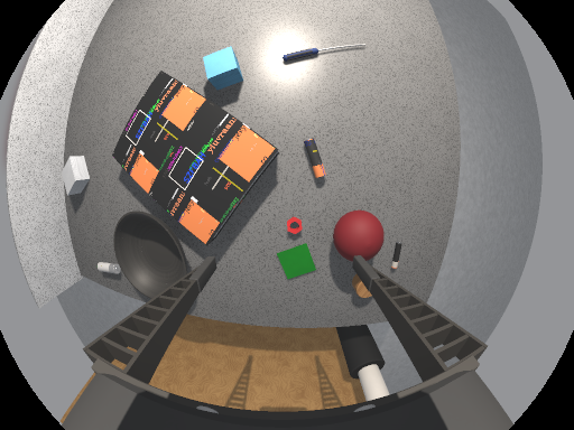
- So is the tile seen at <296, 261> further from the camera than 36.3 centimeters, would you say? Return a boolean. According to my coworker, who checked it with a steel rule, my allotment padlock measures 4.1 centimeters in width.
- False
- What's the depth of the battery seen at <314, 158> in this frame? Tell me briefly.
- About 23.1 centimeters.
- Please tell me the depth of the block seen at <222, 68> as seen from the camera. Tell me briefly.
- Roughly 18 centimeters.
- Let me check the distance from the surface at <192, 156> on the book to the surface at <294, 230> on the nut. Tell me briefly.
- I'd say 16.3 centimeters.
